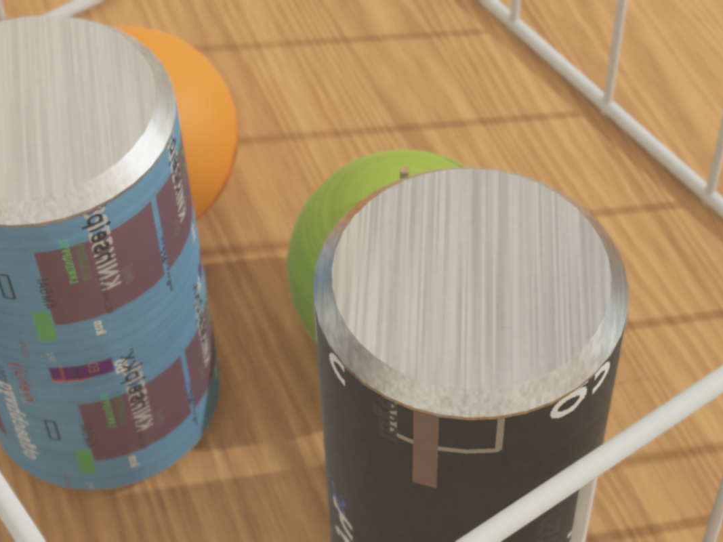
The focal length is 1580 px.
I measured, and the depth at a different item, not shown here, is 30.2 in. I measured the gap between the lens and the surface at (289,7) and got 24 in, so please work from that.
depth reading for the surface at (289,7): 24 in.
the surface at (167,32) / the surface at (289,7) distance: 1.9 in.
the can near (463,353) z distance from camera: 13.6 in.
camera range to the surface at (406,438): 13.9 in.
